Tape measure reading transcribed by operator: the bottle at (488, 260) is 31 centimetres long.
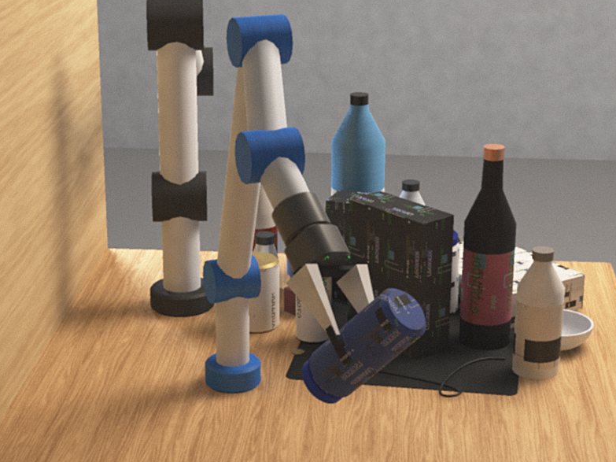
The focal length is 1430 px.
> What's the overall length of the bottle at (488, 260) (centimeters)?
31 centimetres
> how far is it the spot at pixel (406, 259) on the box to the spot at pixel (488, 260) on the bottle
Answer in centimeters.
12 centimetres
